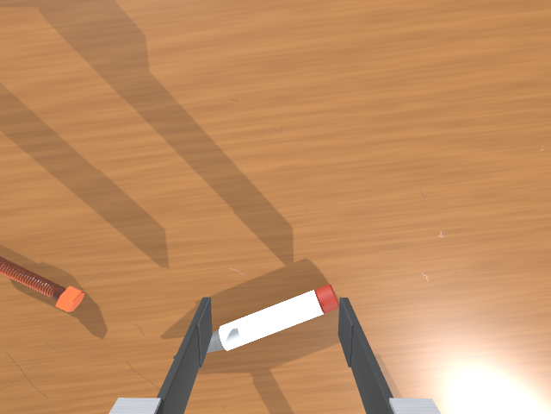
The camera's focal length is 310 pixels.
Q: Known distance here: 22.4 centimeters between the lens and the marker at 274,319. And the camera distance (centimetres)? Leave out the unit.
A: 22.4
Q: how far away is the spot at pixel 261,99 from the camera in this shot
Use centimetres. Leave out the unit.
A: 21.4
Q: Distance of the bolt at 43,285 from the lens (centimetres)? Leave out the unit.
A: 22.4
